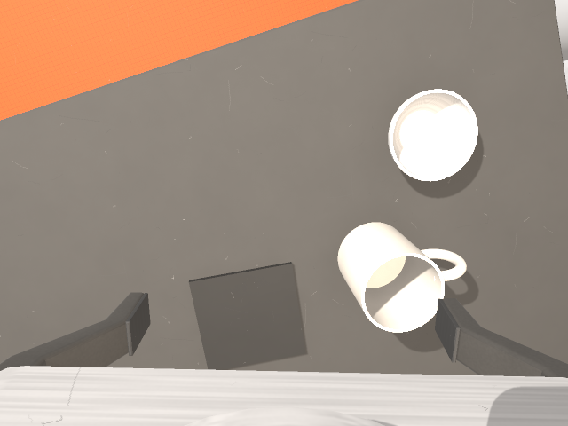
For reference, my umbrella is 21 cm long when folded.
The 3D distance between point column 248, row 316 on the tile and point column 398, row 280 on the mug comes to 16.4 cm.
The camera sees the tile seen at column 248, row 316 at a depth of 51 cm.
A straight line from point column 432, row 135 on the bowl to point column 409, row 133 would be 2.4 cm long.
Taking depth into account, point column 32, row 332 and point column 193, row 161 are 24.4 cm apart.
